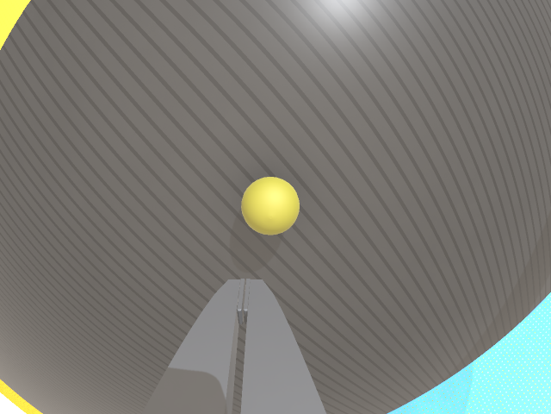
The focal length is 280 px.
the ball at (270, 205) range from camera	6.7 inches
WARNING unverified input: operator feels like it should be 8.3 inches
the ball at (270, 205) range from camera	6.7 inches
